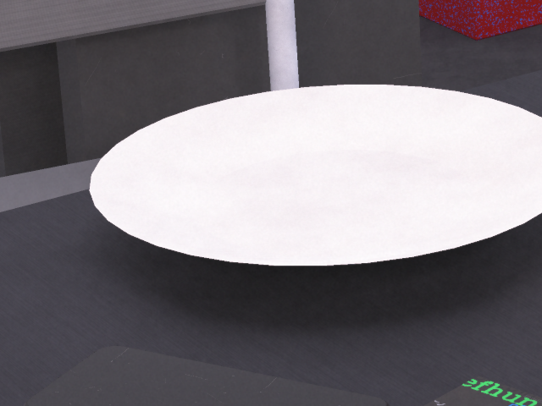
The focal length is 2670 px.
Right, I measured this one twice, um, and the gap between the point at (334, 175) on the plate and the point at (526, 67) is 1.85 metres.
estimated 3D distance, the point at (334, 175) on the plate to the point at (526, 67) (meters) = 1.85
